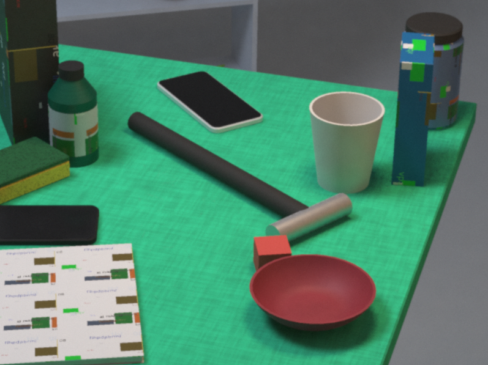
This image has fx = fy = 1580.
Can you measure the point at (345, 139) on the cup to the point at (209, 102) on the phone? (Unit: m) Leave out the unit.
0.29
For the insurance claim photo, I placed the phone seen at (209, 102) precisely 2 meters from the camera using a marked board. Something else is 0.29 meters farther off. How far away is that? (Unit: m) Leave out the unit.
2.29
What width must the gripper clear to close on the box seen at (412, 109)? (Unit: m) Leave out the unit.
0.04
